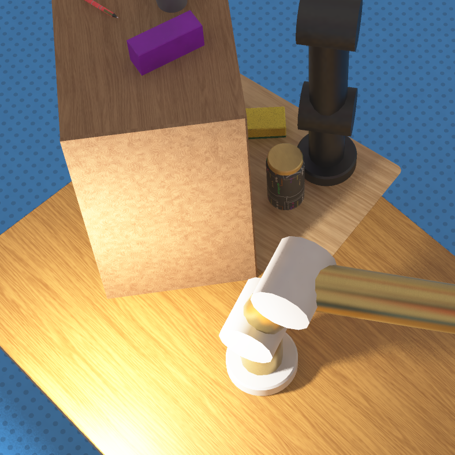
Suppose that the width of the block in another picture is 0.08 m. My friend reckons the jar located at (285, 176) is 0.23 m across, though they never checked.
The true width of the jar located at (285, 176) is 0.08 m.
